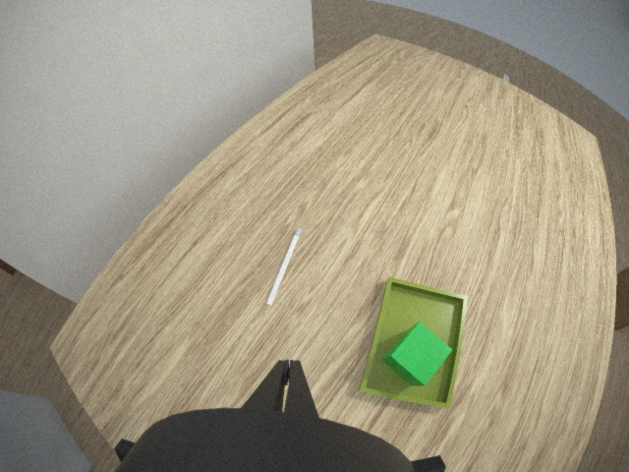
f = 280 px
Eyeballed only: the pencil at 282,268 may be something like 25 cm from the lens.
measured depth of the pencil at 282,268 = 34.5 cm
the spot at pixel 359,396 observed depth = 27.1 cm
